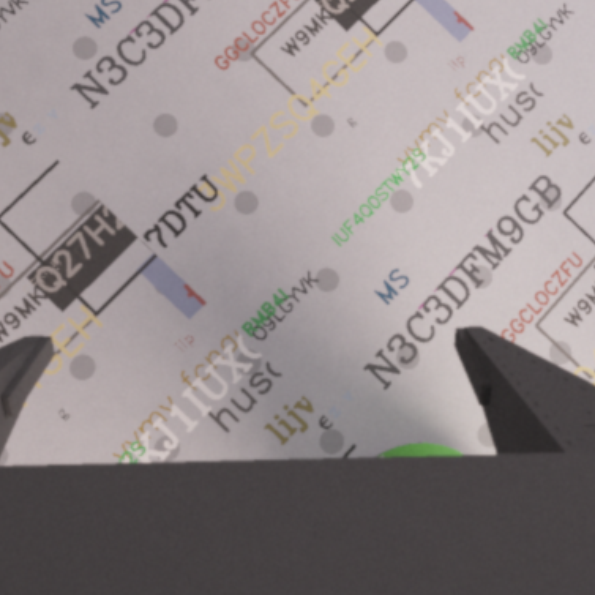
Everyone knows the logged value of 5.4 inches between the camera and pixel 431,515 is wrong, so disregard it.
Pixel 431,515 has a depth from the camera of 2.5 inches.
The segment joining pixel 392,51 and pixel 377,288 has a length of 3.7 inches.
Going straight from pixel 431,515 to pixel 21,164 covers 8.9 inches.
